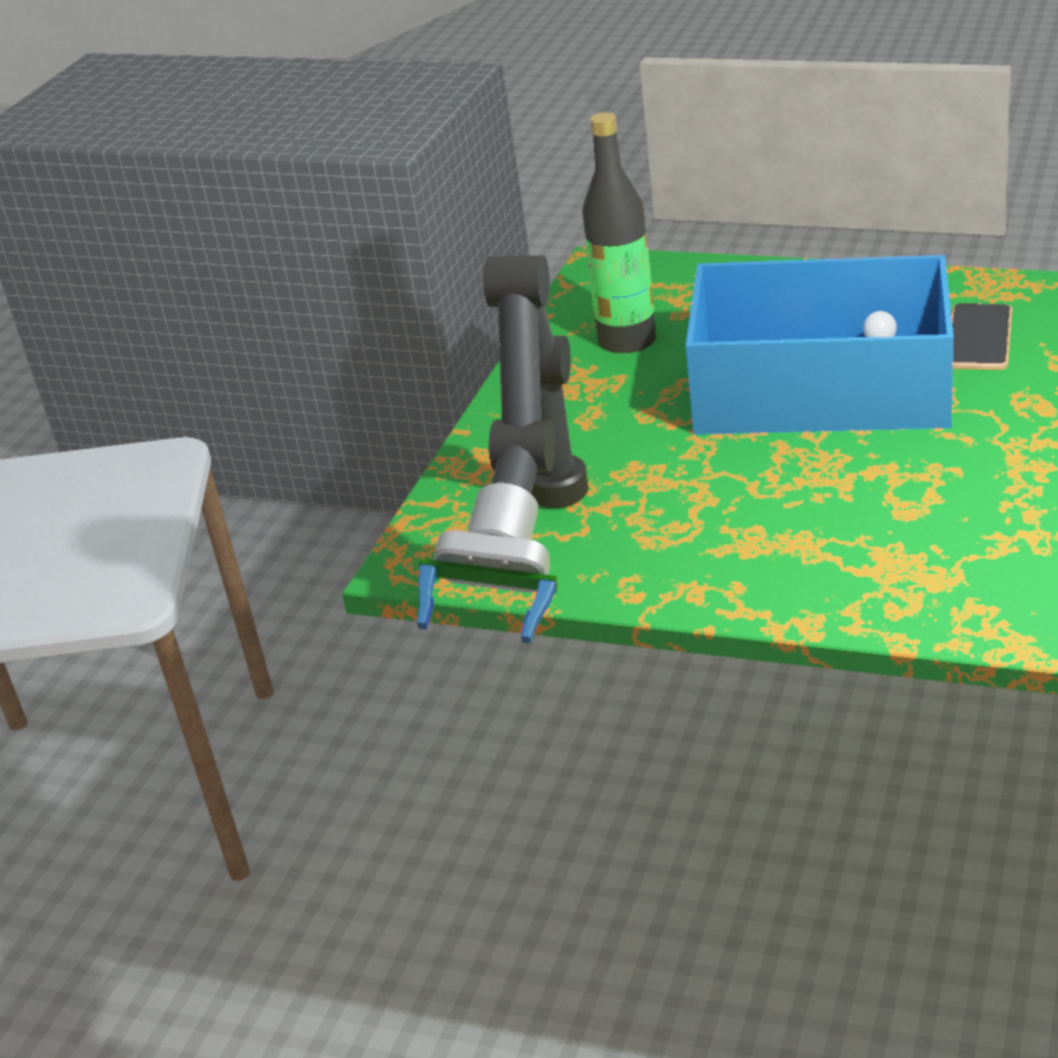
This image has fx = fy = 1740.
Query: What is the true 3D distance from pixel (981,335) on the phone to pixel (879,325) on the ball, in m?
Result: 0.15 meters
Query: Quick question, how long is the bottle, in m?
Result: 0.31 meters
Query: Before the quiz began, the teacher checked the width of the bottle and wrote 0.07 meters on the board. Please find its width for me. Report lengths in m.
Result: 0.07 meters
